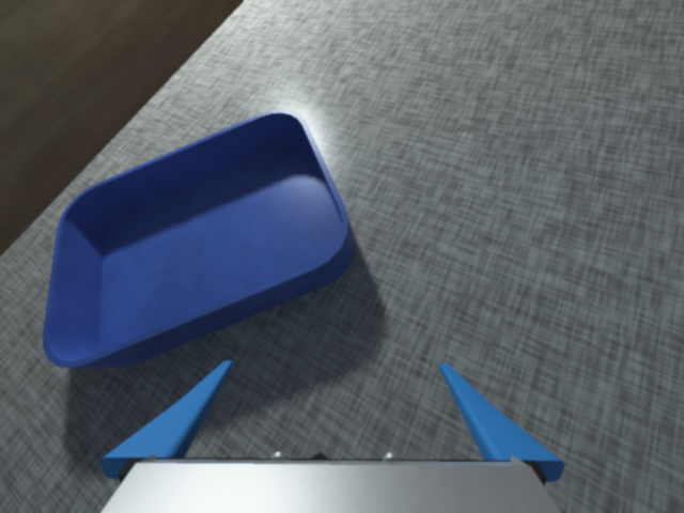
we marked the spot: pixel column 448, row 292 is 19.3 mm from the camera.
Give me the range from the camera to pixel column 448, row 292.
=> 19.3 mm can't be right. It looks like about 19.3cm.
